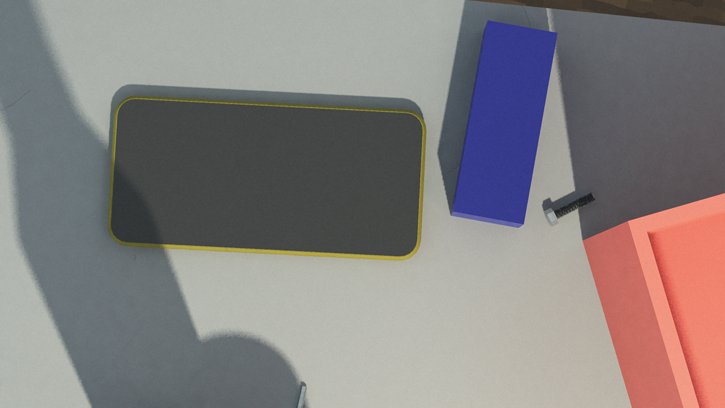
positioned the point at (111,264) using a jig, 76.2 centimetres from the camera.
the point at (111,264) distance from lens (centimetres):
76.2
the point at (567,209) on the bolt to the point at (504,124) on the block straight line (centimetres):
4.6
